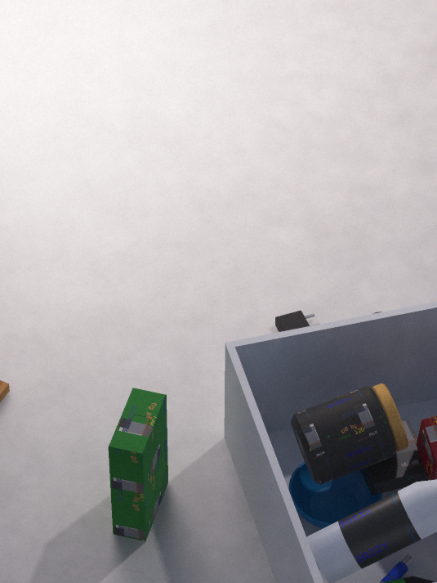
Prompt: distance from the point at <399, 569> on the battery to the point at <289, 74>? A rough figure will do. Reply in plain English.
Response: The 3D distance between the point at <399, 569> on the battery and the point at <289, 74> comes to 0.9 m.

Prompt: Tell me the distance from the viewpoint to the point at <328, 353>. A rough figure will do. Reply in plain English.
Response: The distance between the lens and the point at <328, 353> is 2.4 m.

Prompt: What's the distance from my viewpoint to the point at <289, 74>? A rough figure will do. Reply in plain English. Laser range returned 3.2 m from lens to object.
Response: The z-distance from the camera to the point at <289, 74> is 3.2 m.

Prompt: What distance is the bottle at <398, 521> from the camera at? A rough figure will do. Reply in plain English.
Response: The camera sees the bottle at <398, 521> at a depth of 2.4 m.

